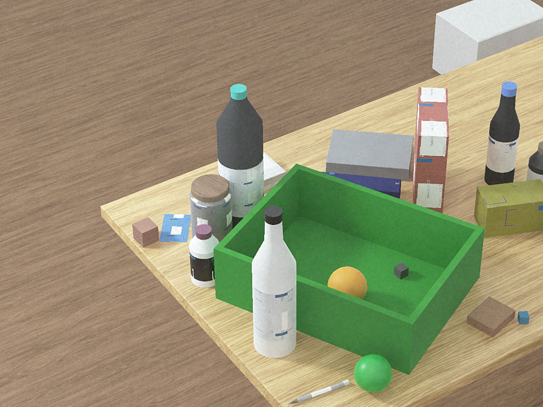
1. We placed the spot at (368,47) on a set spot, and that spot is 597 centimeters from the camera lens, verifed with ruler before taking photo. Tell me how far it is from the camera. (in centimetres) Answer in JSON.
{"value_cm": 597}
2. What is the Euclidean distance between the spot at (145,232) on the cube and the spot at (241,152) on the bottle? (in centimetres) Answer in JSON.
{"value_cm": 32}
